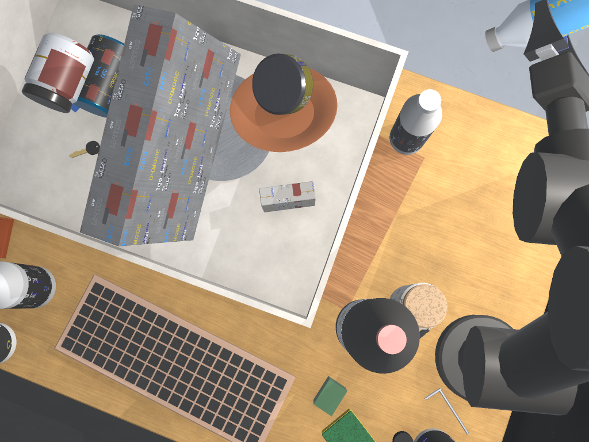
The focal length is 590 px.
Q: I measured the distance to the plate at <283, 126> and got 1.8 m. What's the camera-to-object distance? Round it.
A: 1.8 m
